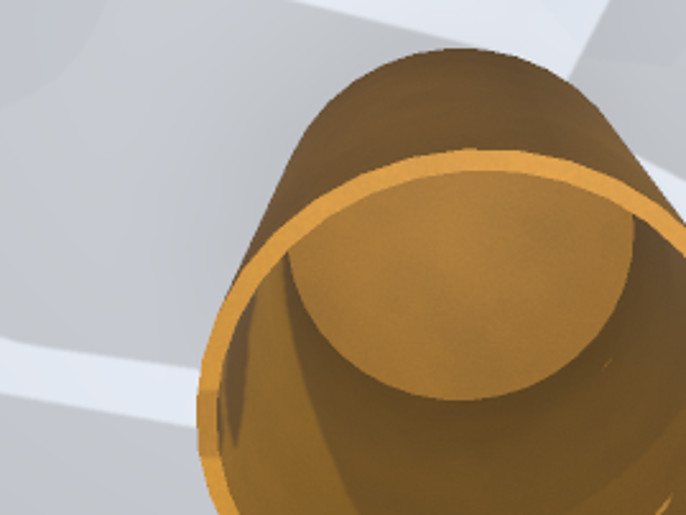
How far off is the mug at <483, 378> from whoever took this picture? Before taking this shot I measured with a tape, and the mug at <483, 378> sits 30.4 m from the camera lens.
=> That 30.4 m doesn't fit this picture. I'd estimate 30.4 cm.
